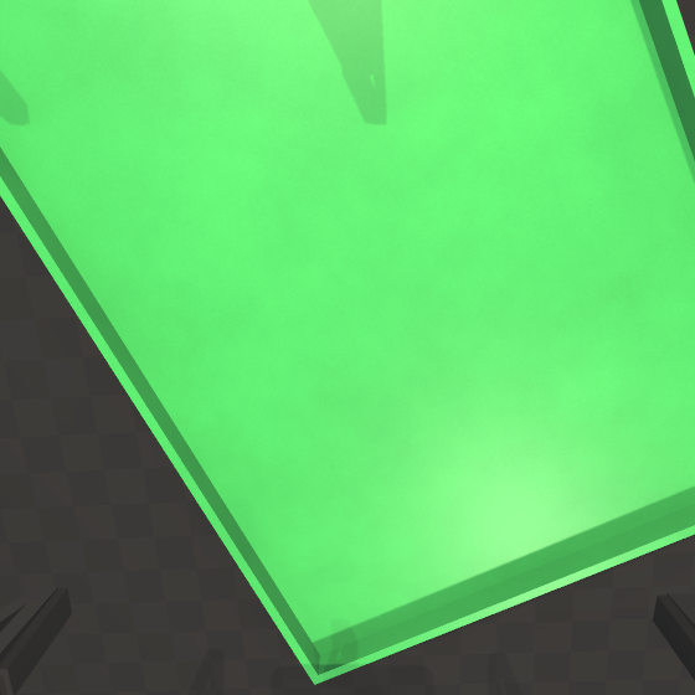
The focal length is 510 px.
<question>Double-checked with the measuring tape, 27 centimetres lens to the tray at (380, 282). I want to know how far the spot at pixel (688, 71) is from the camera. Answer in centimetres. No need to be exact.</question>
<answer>23 centimetres</answer>
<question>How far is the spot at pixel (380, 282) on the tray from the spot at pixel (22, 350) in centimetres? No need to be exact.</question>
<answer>20 centimetres</answer>
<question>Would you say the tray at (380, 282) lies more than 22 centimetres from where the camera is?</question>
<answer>yes</answer>
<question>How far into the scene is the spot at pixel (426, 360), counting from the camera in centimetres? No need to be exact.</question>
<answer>28 centimetres</answer>
